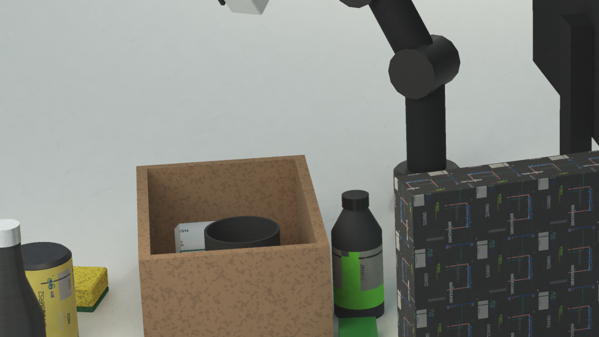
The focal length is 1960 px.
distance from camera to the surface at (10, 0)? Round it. 360 cm.
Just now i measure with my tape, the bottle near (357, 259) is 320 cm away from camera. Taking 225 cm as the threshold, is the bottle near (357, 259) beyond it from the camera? Yes.
